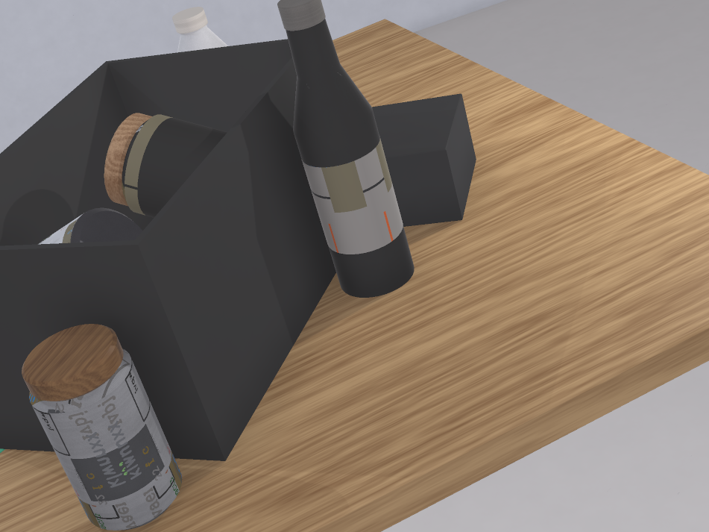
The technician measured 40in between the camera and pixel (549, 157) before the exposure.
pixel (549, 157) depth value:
40in
